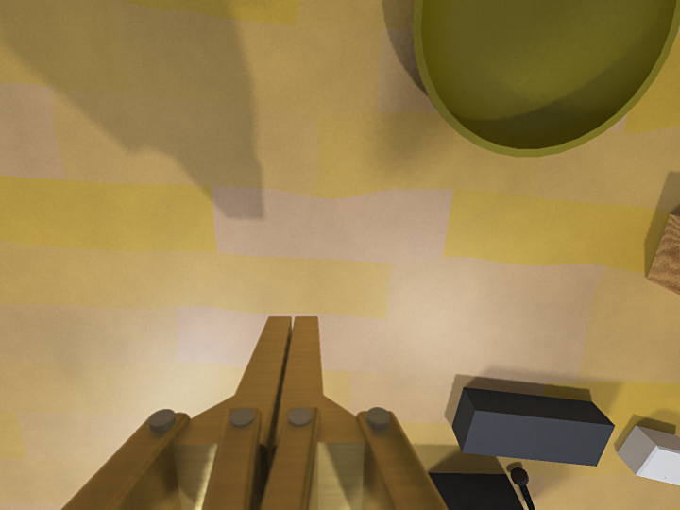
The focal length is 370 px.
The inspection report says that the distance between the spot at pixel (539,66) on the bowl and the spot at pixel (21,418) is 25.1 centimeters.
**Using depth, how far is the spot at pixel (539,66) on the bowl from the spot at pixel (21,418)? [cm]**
Using the given value, 25.1 centimeters.

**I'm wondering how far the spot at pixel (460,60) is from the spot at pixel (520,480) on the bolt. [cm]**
It comes to 18.1 centimeters.

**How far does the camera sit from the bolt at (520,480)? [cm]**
The depth is 17.4 centimeters.

